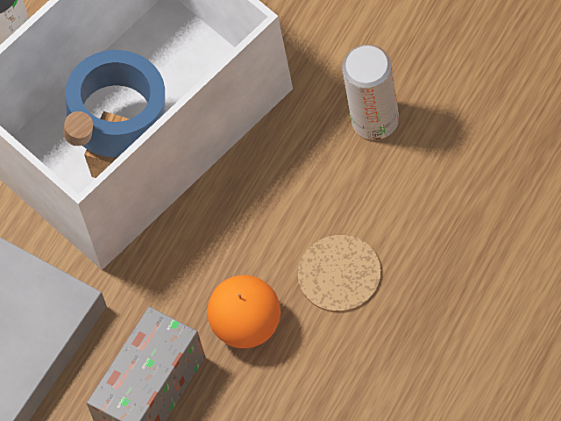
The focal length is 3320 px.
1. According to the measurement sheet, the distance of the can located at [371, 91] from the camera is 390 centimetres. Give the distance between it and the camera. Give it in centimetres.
390 cm
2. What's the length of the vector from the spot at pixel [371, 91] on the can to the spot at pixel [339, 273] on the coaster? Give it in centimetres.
22 cm
